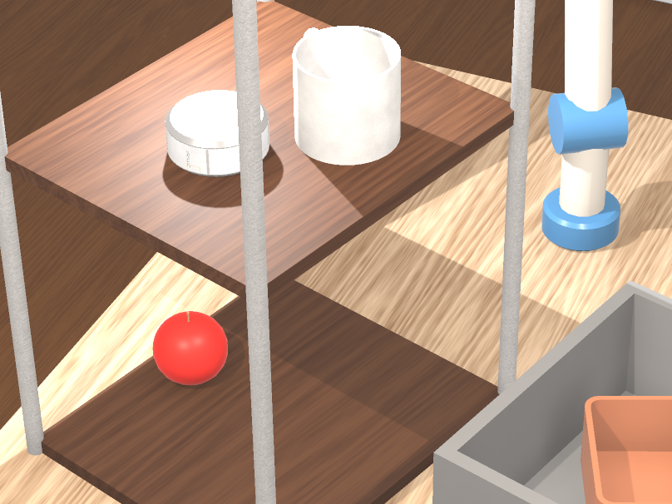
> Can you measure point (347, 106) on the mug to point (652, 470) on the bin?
It's about 47 cm.
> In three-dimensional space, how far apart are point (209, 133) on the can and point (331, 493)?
Roughly 37 cm in a straight line.
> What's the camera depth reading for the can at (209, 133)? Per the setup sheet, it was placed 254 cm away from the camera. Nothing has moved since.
The camera is 254 cm from the can at (209, 133).
